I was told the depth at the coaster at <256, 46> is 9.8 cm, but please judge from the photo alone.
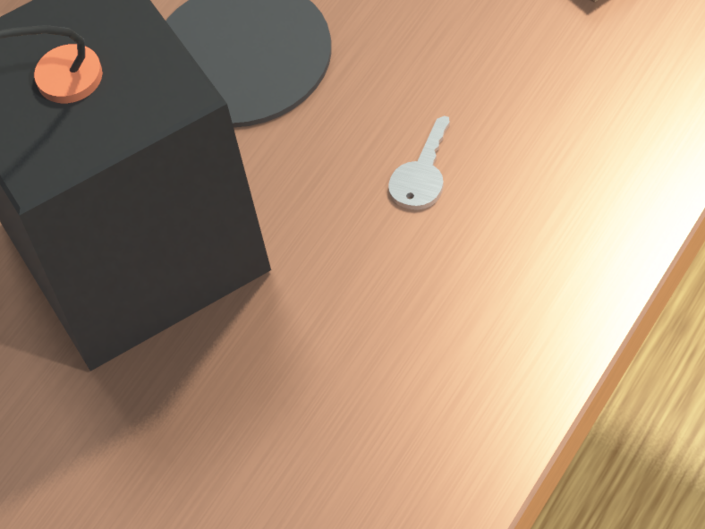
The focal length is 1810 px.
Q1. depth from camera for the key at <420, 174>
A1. 92.7 cm

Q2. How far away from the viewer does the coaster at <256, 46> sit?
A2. 98.5 cm

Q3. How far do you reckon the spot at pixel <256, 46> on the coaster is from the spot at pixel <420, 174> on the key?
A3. 12.8 cm

